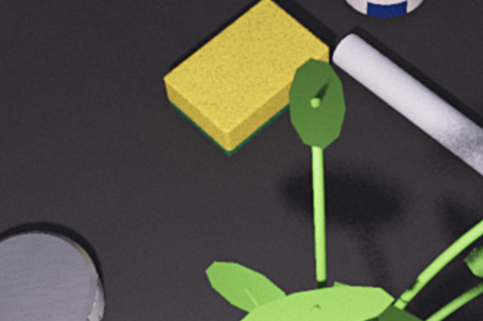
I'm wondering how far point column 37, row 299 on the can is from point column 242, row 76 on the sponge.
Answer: around 209 mm
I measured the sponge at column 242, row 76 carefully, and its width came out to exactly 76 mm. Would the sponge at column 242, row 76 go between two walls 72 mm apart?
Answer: no
